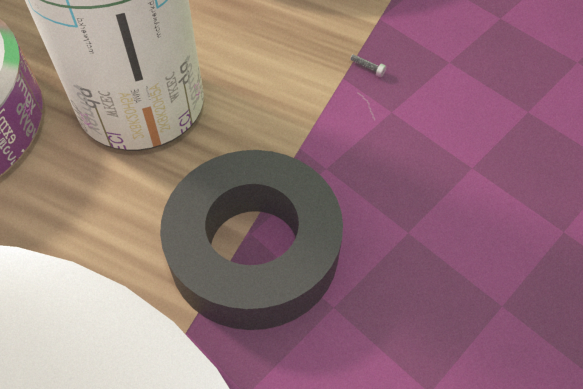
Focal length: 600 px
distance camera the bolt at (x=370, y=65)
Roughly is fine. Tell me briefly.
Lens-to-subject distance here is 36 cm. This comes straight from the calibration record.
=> Measured from the camera, the bolt at (x=370, y=65) is 36 cm away.
